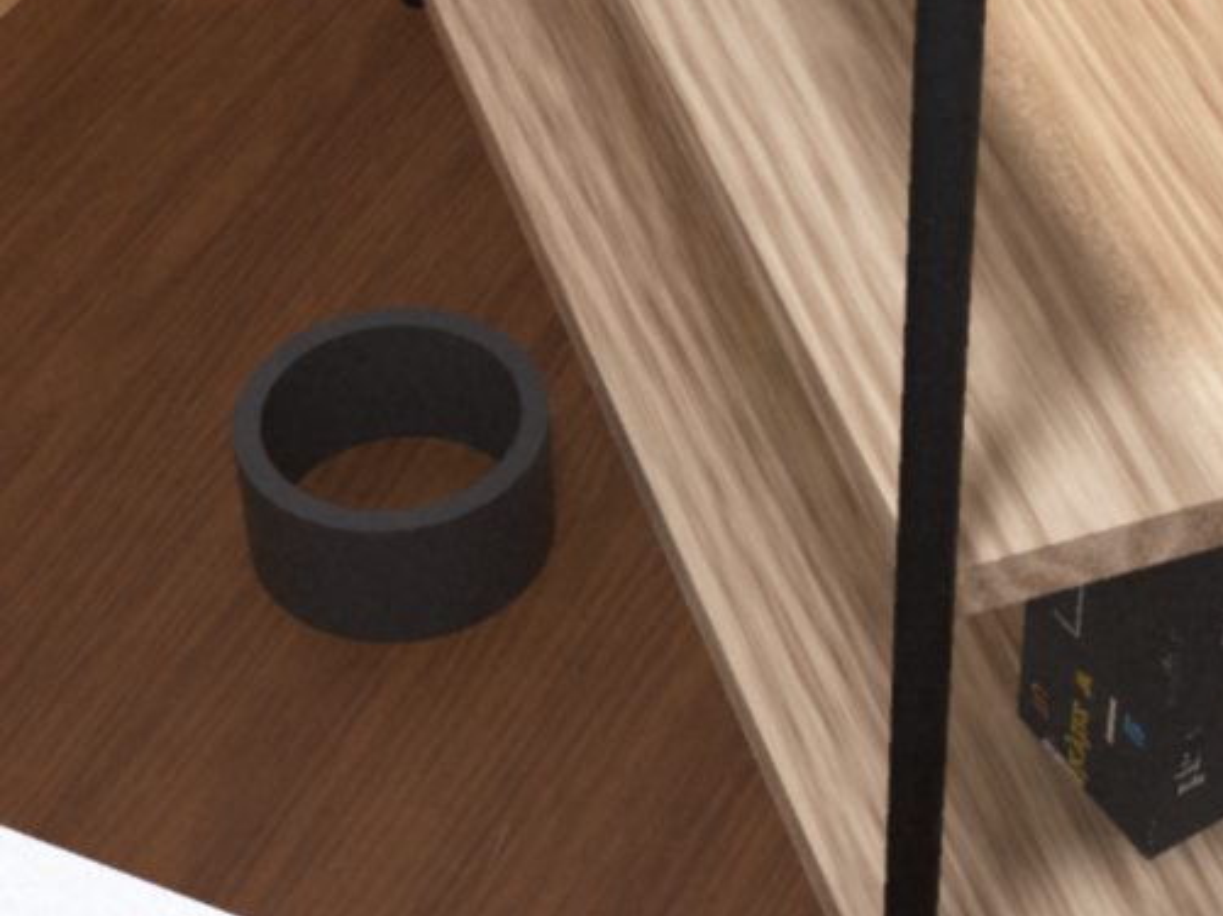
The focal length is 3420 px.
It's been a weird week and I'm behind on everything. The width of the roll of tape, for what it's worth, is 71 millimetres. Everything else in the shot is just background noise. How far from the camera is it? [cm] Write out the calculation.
Physical size = 7.1 cm (from the question)
Edge pixels: (239, 489), (550, 461)
Size in the image = √((550 − 239)² + (489 − 461)²) = 312 px
Distance = focal length × physical size ÷ size in the image = 3420 × 7.1 ÷ 312 = 77.8 cm
